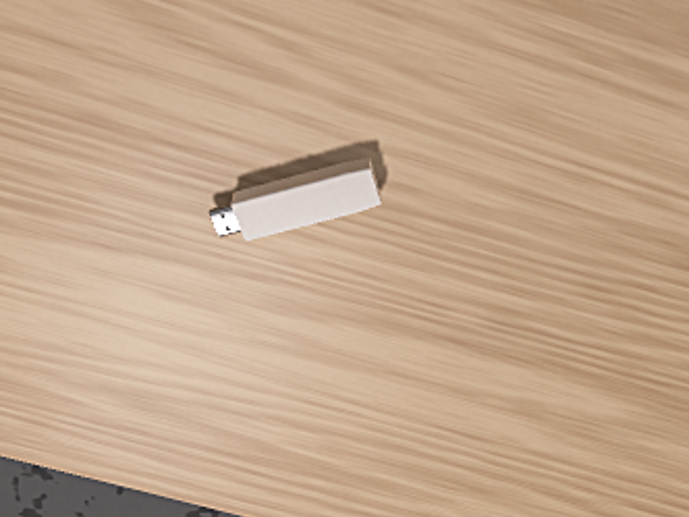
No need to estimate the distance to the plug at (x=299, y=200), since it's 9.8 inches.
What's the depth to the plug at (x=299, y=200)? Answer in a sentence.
Along the camera's viewing axis, the plug at (x=299, y=200) is 9.8 inches out.
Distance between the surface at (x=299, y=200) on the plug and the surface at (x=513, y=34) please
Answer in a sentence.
The direct distance between the surface at (x=299, y=200) on the plug and the surface at (x=513, y=34) works out to 2.8 inches.
